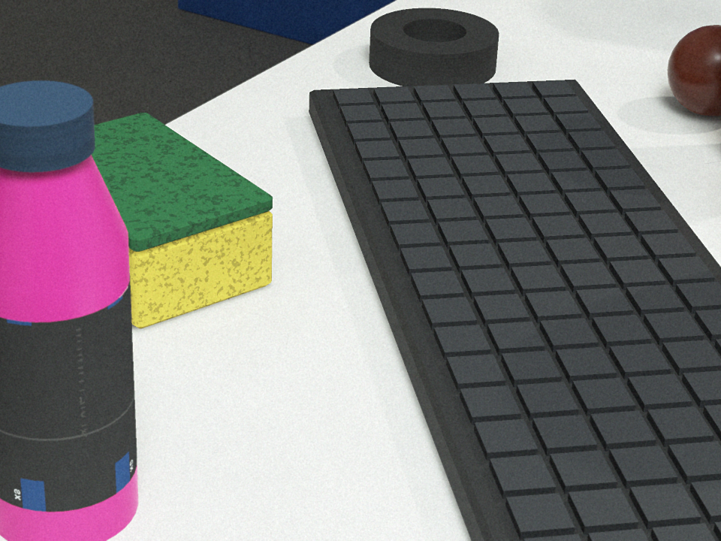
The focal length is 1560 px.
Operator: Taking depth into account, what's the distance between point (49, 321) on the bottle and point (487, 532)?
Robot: My estimate is 13.9 centimetres.
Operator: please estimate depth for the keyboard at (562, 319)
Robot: That's 54.8 centimetres.
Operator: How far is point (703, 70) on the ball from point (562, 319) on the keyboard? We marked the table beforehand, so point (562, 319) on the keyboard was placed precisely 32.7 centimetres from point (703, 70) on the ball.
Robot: Straight line: 32.7 centimetres.
